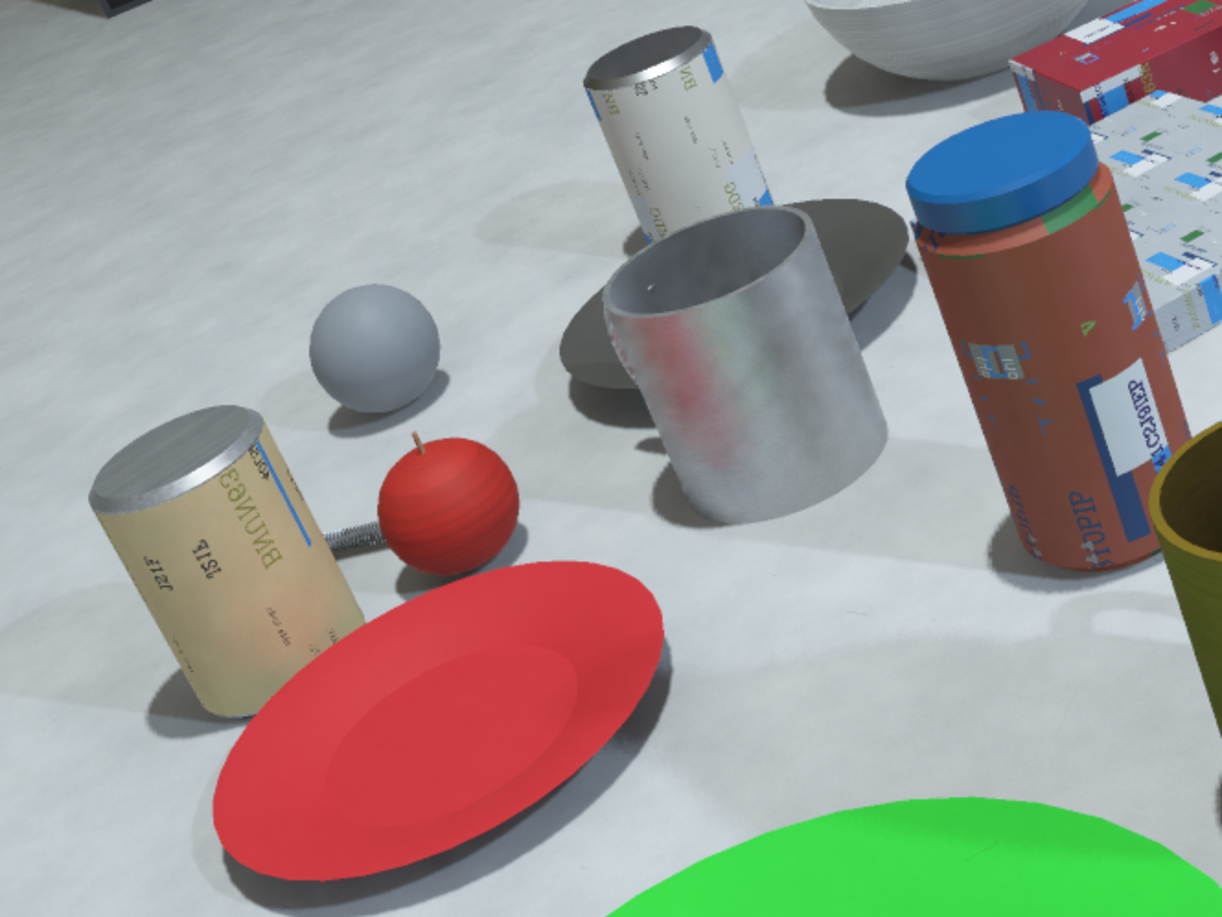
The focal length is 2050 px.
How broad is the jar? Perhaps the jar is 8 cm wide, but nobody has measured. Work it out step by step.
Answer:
Distance from the camera: about 70.1 cm
Opposite edges: (964, 374), (1152, 311)
Span in pixels = sqrt((1152 - 964)^2 + (374 - 311)^2) = 198 px
Physical span = distance from the camera * span in pixels / focal length = 70.1 * 198 / 2050 = 6.8 cm
